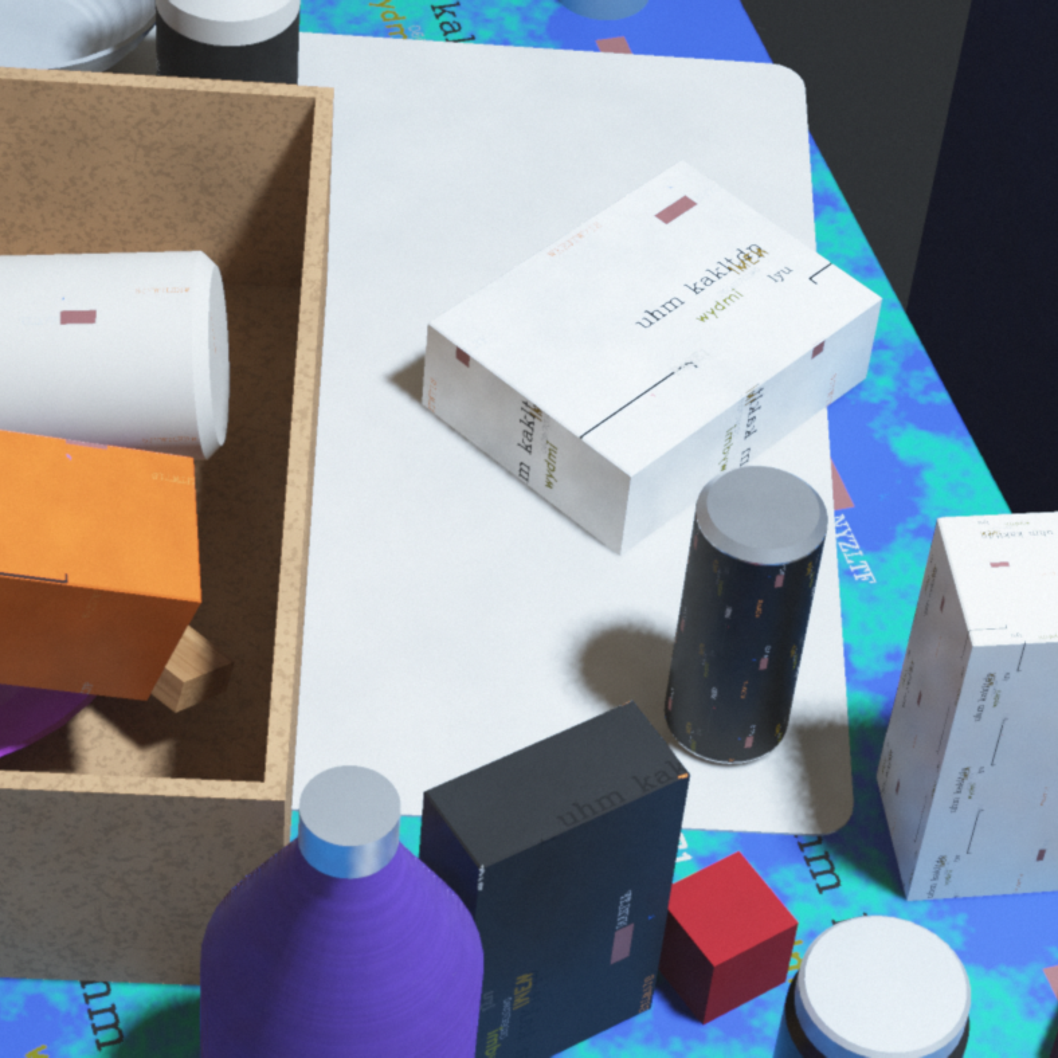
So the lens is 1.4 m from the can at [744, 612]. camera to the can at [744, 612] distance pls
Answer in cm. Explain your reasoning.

Depth = 140.0 cm (your figure)
No estimate is needed, so the answer is 140.0 cm.
